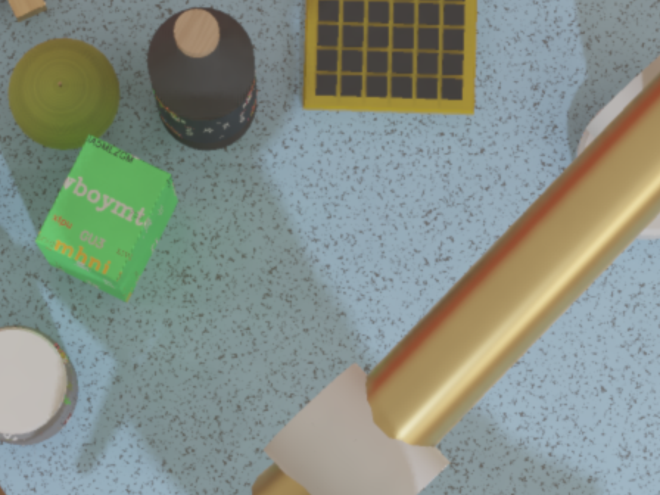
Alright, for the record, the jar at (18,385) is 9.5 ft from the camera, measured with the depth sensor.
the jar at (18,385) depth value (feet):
9.5
